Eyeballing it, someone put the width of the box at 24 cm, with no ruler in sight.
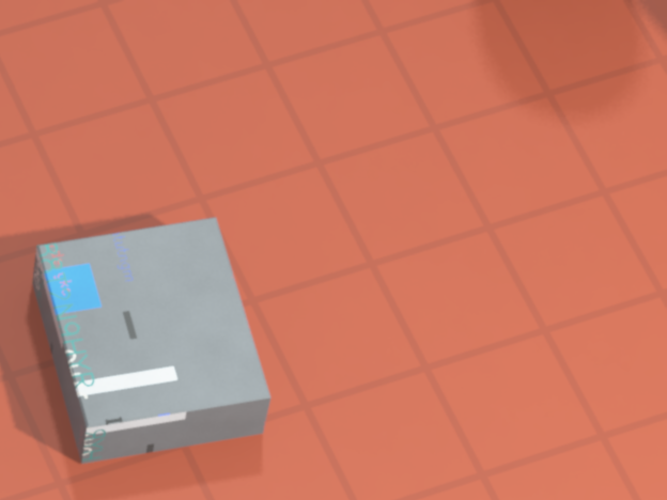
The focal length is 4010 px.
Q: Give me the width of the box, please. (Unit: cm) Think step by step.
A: Depth ≈ 152.5 cm
Opposite edges: (54, 365), (245, 313)
Span in pixels = sqrt((245 - 54)^2 + (365 - 313)^2) = 198 px
Physical span = depth * span in pixels / focal length = 152.5 * 198 / 4010 = 7.5 cm
